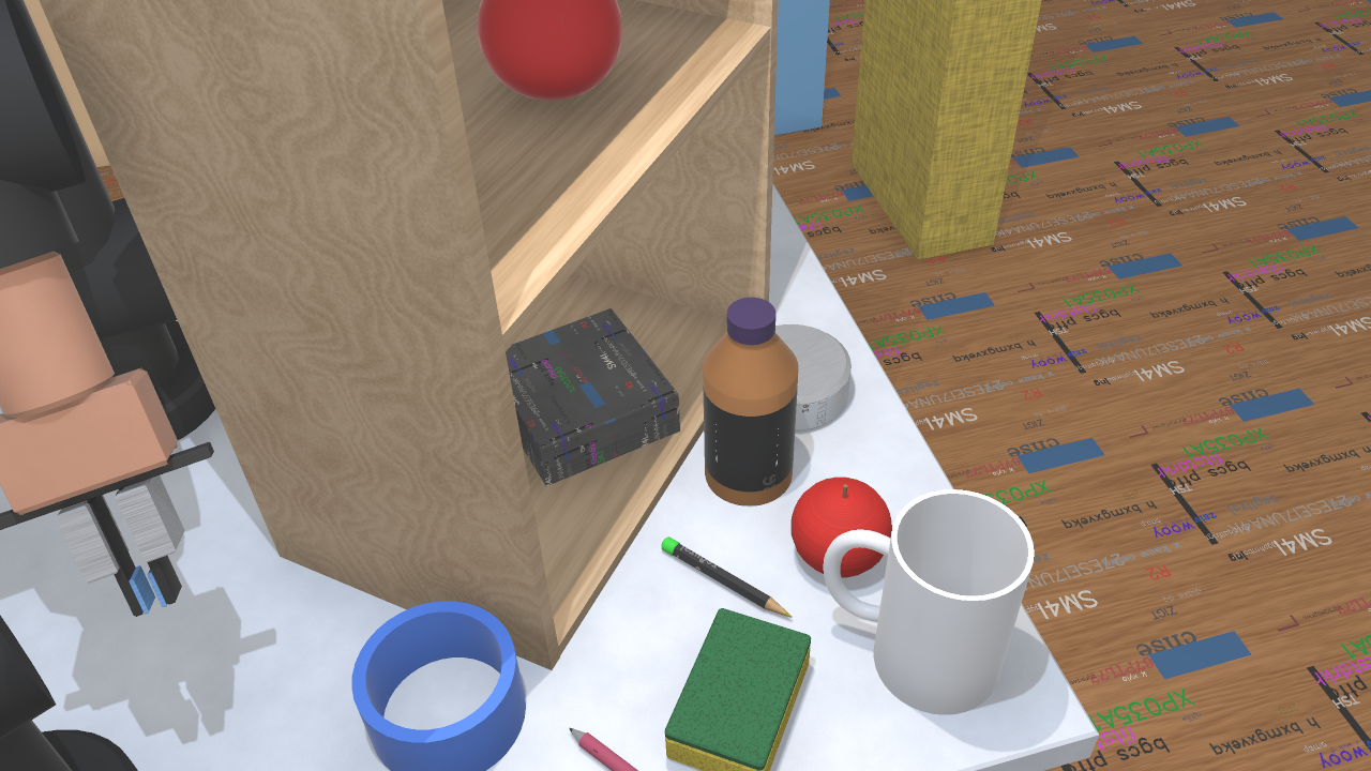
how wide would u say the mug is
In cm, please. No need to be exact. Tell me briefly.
11 cm, roughly.

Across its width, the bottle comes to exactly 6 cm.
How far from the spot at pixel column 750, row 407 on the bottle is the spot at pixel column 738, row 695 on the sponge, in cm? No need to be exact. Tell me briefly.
18 cm

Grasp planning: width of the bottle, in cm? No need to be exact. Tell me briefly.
6 cm

